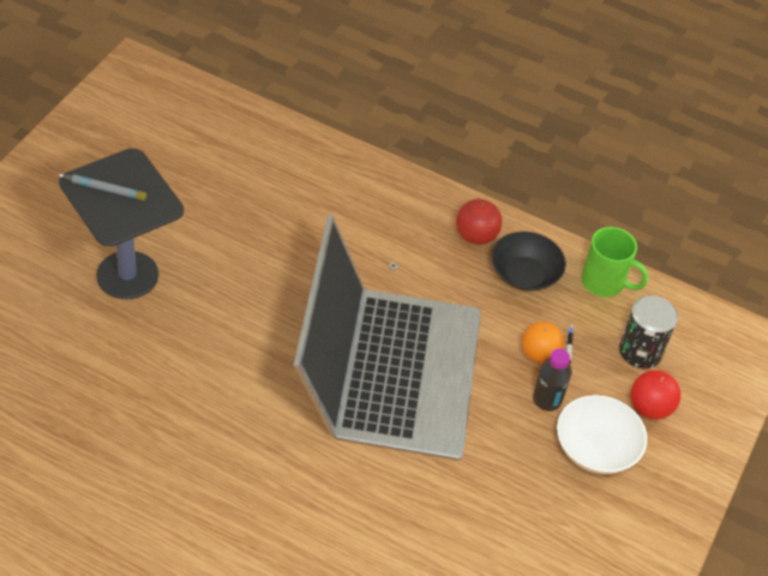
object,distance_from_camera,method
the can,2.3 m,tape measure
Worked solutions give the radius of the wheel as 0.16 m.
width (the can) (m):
0.07
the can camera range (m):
2.3
